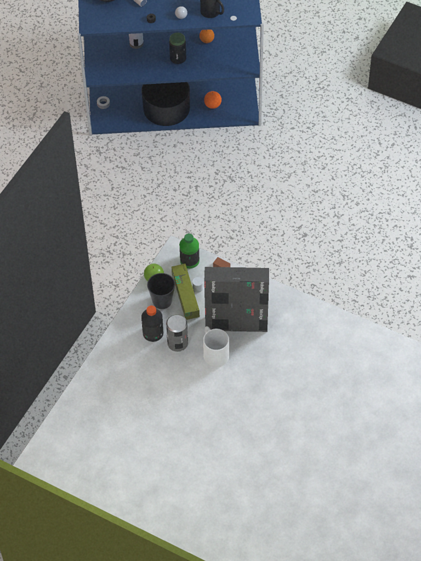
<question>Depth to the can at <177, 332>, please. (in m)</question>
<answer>approximately 4.78 m</answer>
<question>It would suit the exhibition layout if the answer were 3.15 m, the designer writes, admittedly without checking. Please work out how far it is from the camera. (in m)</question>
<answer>approximately 4.78 m</answer>
